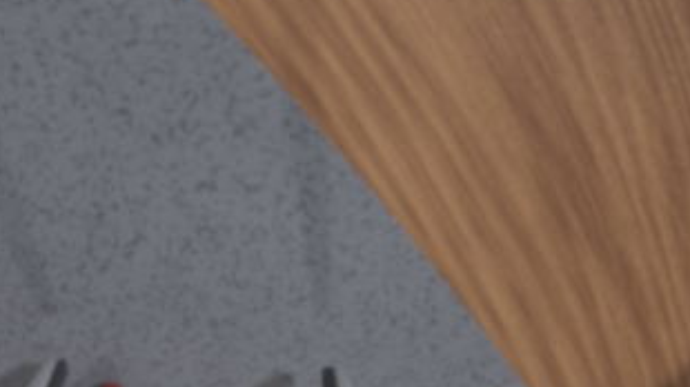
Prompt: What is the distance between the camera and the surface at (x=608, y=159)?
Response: 6 inches

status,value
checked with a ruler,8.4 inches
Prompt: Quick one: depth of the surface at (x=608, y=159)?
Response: 8.4 inches

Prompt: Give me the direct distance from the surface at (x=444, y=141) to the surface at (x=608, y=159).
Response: 2.6 inches

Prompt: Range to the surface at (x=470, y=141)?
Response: 7.9 inches

